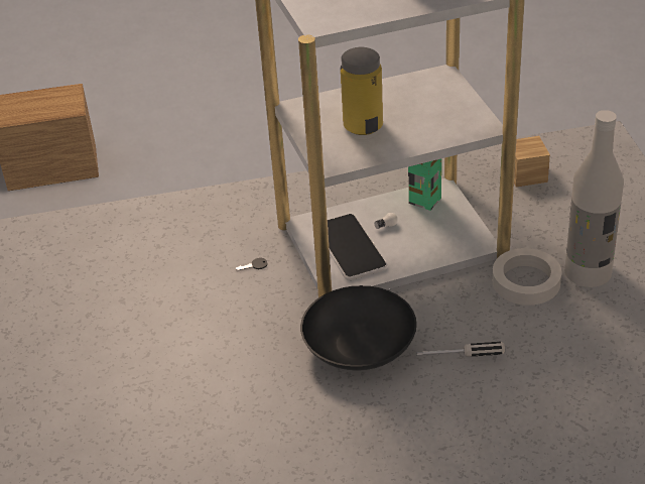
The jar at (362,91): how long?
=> Roughly 13 cm at its longest.
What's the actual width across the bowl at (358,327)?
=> Approximately 17 cm.
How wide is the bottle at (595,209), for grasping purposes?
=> I'd say 8 cm.
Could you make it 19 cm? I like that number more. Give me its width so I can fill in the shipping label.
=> I'd estimate 8 cm.
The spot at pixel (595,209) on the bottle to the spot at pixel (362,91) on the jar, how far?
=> Roughly 39 cm in a straight line.
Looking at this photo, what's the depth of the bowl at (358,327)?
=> 185 cm or so.
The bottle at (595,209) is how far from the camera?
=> The bottle at (595,209) sits about 182 cm away.
